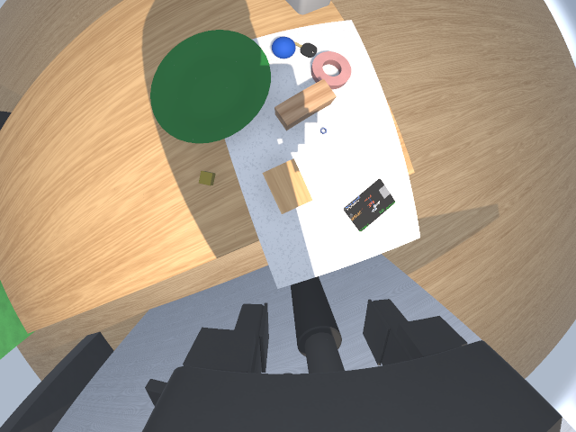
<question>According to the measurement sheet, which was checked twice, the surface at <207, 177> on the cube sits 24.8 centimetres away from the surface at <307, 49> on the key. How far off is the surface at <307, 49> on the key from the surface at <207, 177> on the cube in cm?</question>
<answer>24.8 centimeters</answer>
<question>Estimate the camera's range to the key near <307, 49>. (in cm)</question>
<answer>~30.7 centimeters</answer>
